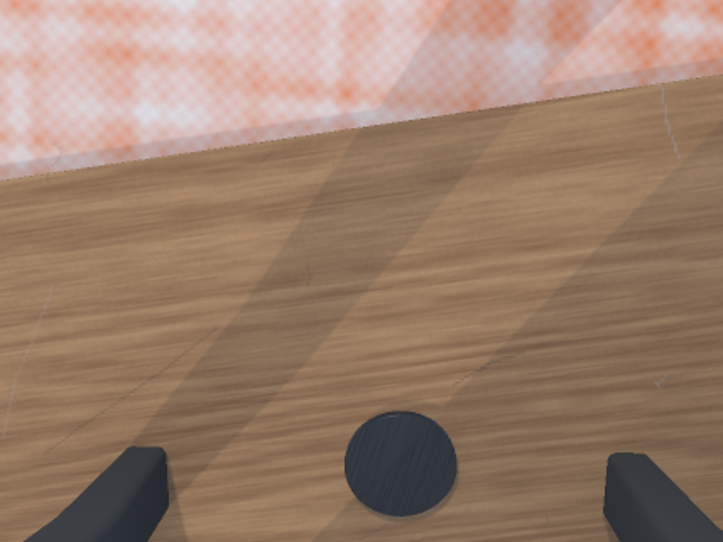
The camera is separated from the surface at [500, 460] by 0.123 meters.
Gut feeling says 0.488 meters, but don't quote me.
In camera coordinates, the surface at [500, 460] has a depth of 0.123 meters.
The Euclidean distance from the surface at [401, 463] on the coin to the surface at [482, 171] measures 0.052 meters.
